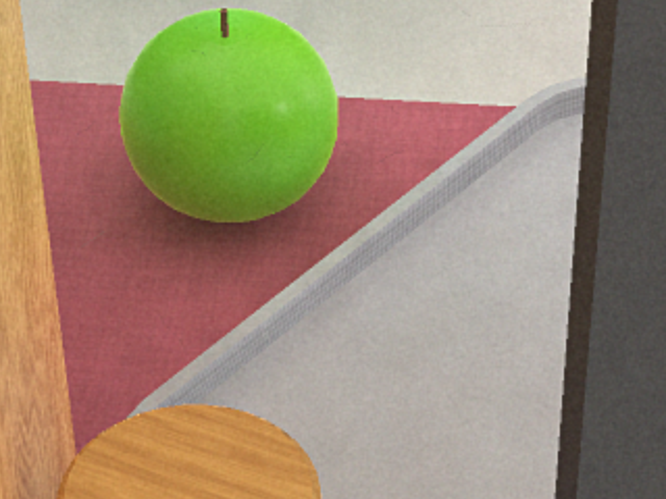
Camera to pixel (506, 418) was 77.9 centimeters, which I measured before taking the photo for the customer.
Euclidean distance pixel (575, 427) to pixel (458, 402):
34.4 centimeters.
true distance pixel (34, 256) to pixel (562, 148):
28.6 centimeters.
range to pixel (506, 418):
77.9 centimeters.
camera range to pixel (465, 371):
79.5 centimeters.
